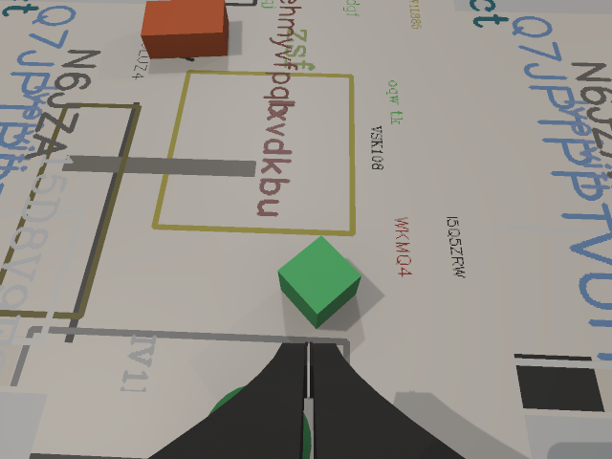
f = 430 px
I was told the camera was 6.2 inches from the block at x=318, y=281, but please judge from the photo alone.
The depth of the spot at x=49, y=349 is 8.8 inches.
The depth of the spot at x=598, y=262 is 9.6 inches.
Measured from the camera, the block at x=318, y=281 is 8.2 inches away.
